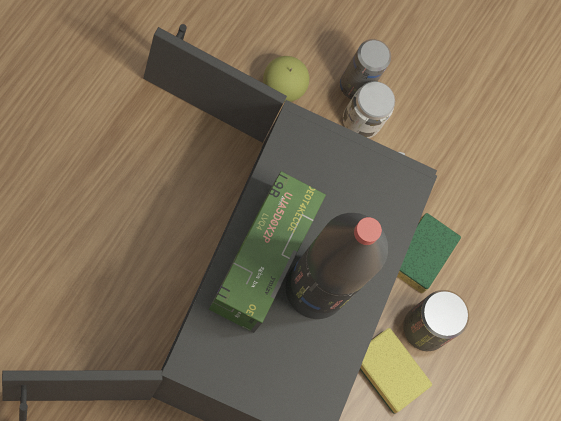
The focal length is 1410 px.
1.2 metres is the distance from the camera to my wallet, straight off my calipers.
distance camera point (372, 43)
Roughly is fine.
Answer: 2.2 metres
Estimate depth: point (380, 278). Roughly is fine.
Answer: 2 metres
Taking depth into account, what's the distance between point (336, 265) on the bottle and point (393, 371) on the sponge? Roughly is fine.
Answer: 0.4 metres
